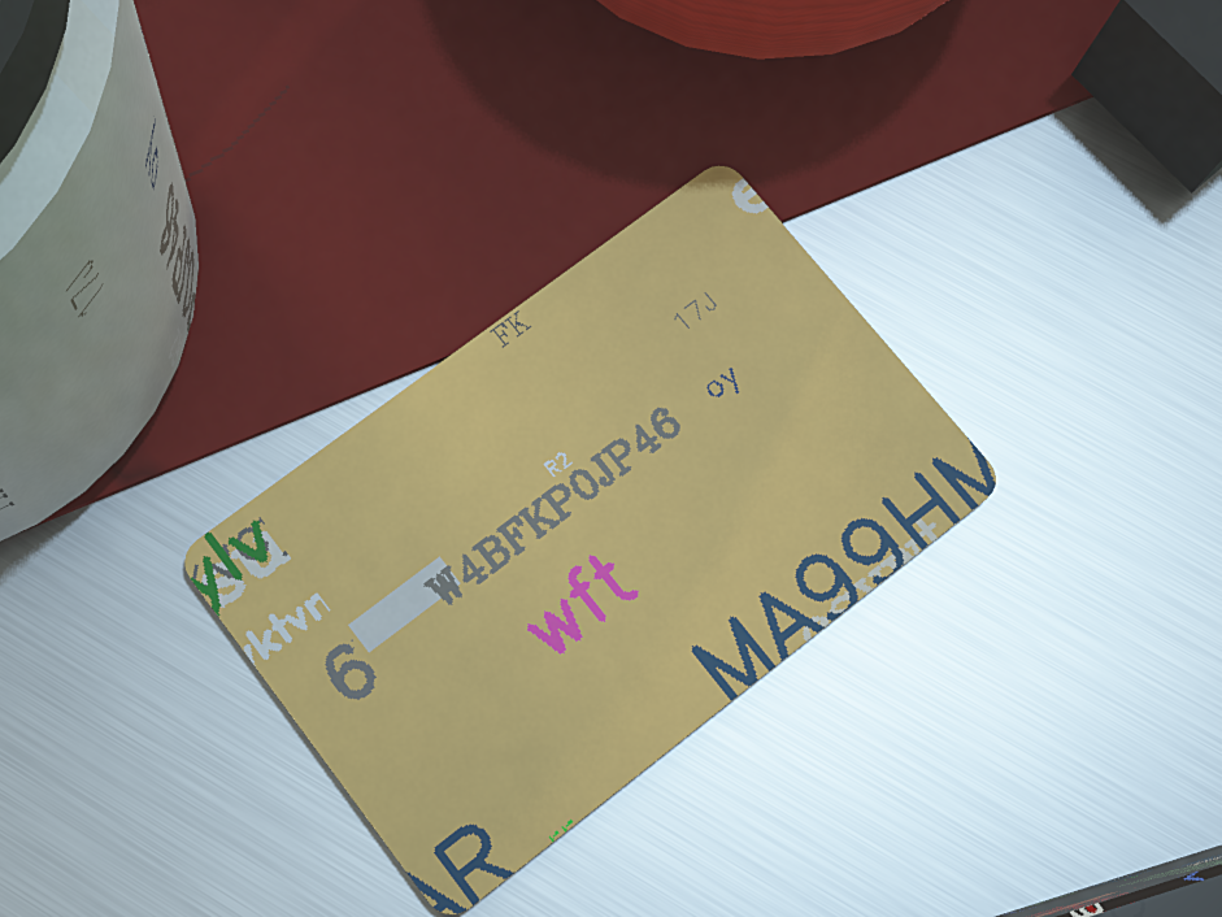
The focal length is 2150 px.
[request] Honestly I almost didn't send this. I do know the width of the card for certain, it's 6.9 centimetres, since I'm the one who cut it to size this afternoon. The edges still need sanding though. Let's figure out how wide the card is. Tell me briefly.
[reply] The width across the card works out to 6.9 centimetres.
